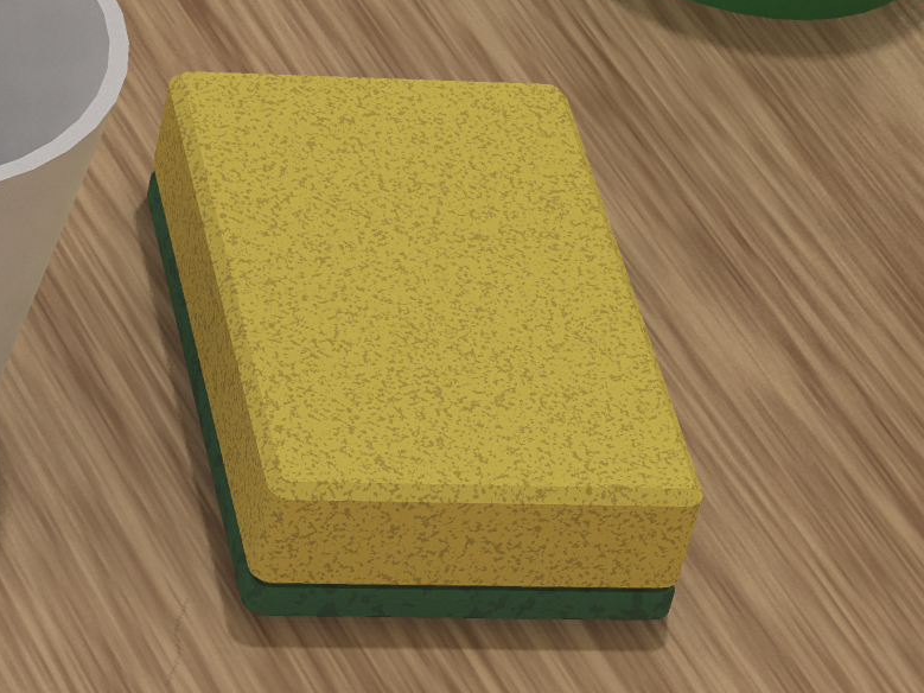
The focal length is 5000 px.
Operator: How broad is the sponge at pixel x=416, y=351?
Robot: 2.9in
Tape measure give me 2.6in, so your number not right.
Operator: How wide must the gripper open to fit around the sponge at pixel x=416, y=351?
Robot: 2.6in
